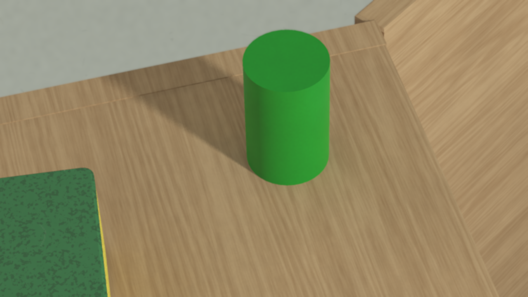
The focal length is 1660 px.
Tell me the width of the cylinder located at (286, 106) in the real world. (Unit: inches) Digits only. 1
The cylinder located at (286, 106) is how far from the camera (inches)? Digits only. 21
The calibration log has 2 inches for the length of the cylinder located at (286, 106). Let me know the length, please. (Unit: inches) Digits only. 2
